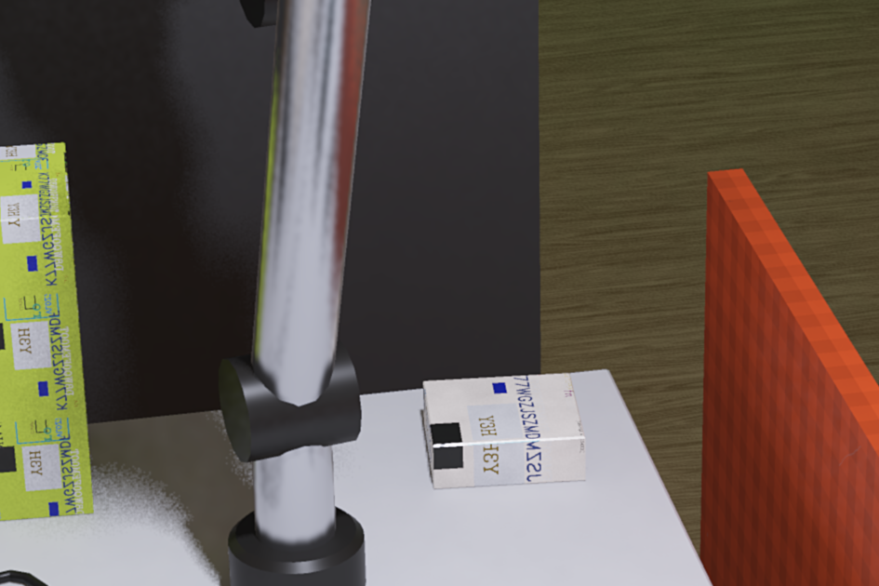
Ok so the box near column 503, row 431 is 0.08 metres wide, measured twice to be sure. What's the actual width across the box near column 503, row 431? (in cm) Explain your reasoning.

Actual size ≈ 8.0 cm (as stated)
So the width is 8.0 cm.
